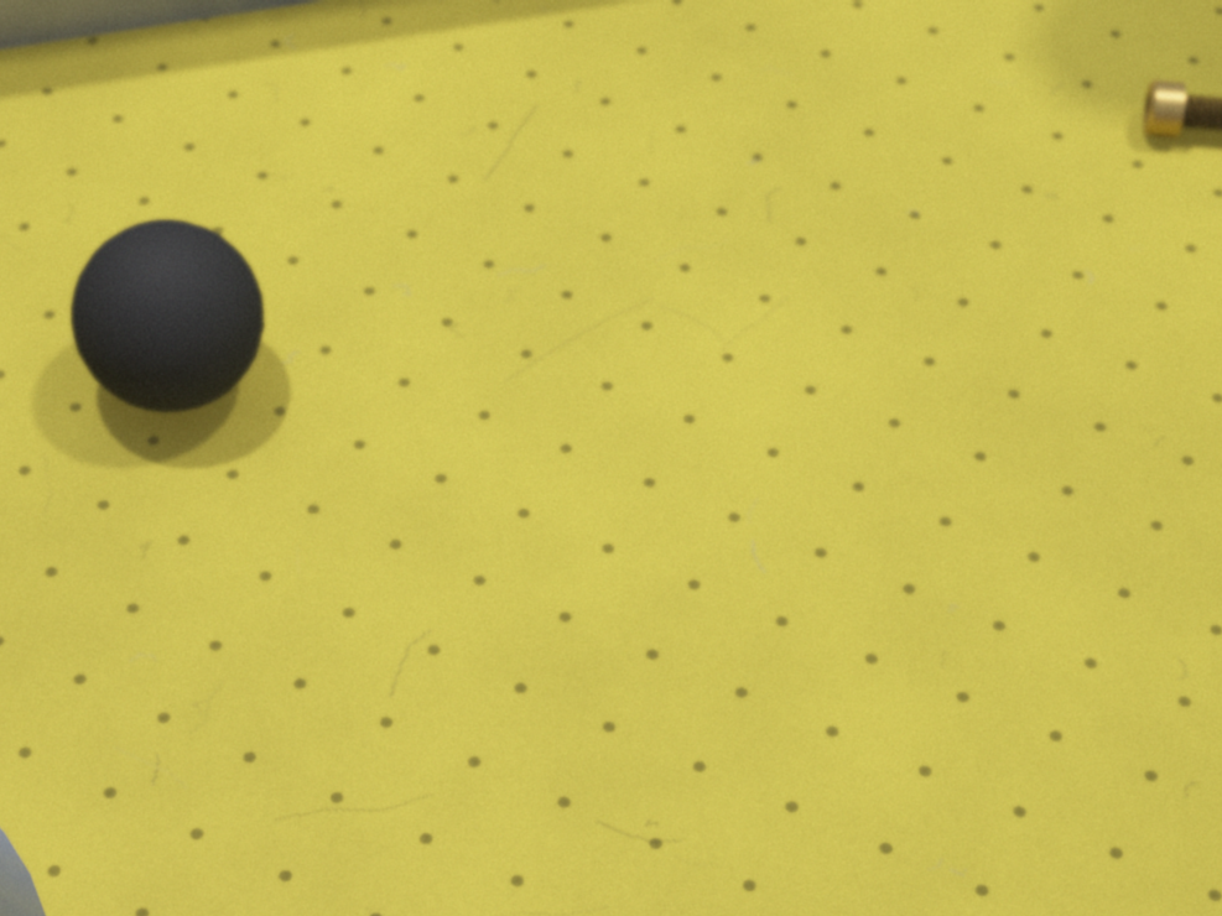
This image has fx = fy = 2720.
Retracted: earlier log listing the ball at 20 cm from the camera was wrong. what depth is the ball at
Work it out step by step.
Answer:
Actual size ≈ 2.8 cm
Opposite edges: (71, 315), (264, 315)
Size in the image = 264 - 71 = 193 px
Depth = focal length * actual size / size in the image = 2720 * 2.8 / 193 = 39.5 cm
